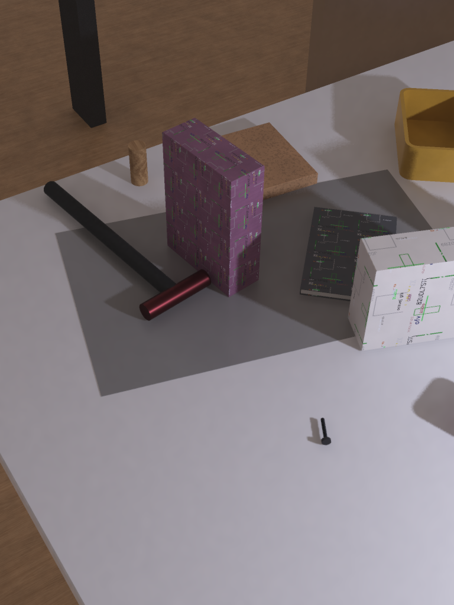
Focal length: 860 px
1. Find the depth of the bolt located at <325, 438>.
About 106.2 centimeters
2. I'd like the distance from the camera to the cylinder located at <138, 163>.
About 140.1 centimeters
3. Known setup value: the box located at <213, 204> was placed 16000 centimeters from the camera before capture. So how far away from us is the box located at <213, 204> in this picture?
It looks closer to 116.3 centimeters, so I'd double-check that 16000 centimeters.
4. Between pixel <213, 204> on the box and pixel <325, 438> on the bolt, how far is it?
About 34.5 centimeters
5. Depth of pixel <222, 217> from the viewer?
About 116 centimeters
